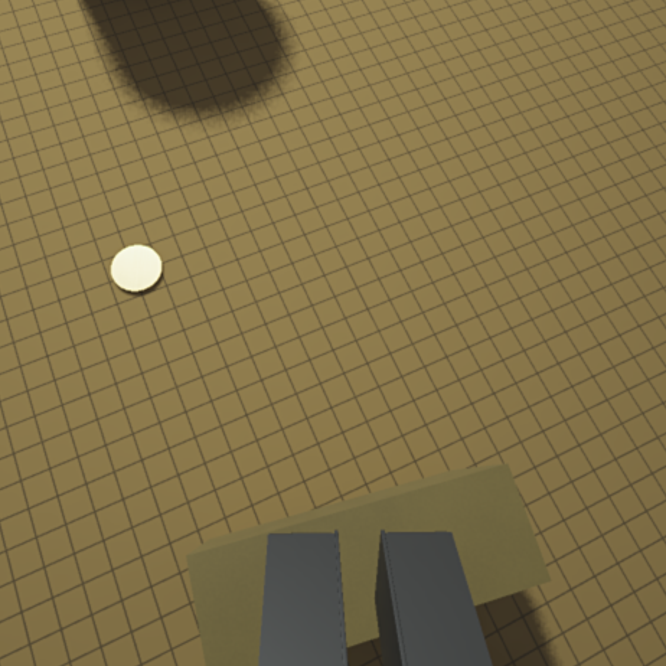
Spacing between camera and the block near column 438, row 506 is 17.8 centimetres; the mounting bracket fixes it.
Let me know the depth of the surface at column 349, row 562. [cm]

roughly 16.9 centimetres

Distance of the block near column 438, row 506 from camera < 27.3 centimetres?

yes

